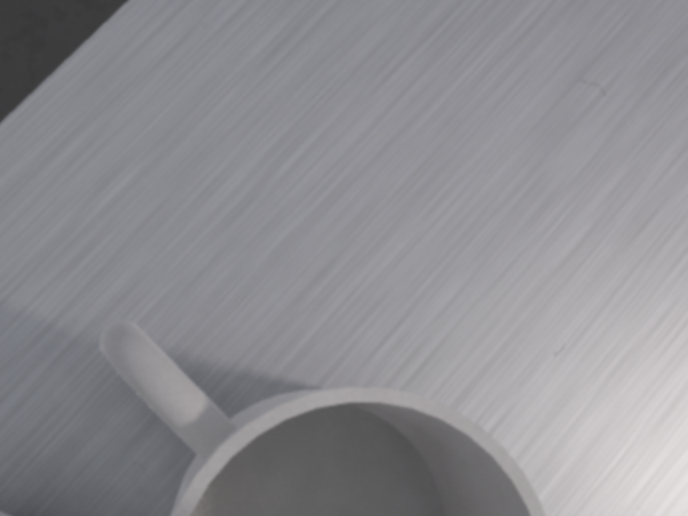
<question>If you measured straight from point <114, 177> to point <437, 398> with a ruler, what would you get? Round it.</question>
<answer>11 cm.</answer>
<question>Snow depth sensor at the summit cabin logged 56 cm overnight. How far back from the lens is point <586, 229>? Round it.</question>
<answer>27 cm.</answer>
